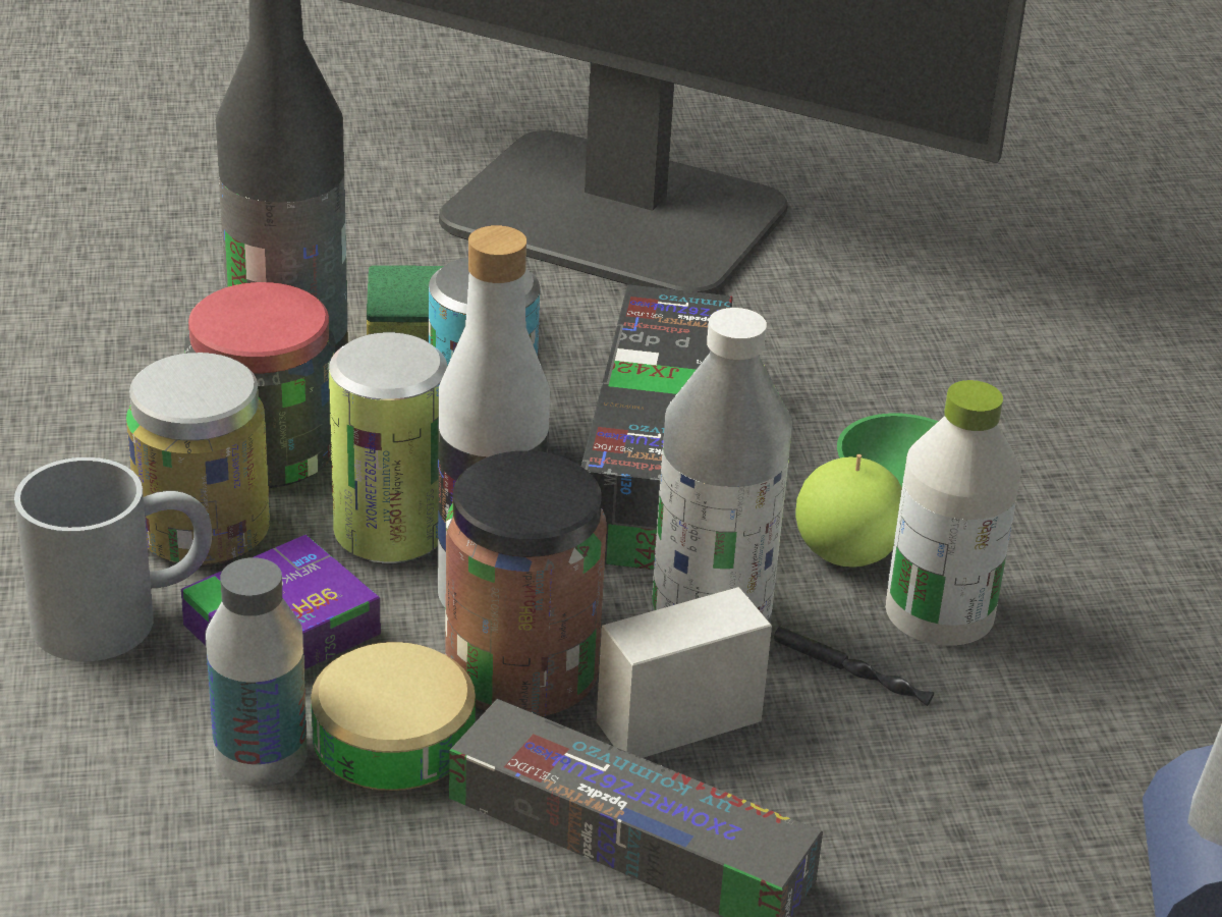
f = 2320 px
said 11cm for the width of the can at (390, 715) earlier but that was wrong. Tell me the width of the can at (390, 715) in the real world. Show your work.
Distance ≈ 119.2 cm
Edge pixels: (312, 716), (474, 716)
Apparent size = 474 - 312 = 162 px
Physical size = distance * apparent size / focal length = 119.2 * 162 / 2320 = 8.3 cm
